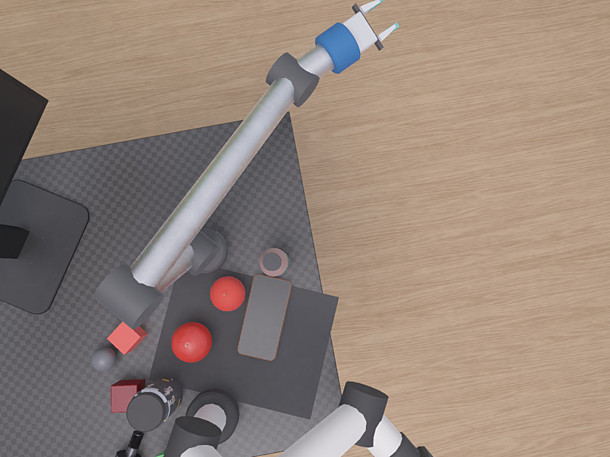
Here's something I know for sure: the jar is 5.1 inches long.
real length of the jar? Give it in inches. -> 5.1
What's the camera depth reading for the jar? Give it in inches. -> 36.8
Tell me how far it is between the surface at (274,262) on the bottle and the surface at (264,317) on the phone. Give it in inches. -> 7.3
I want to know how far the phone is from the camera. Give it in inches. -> 42.4
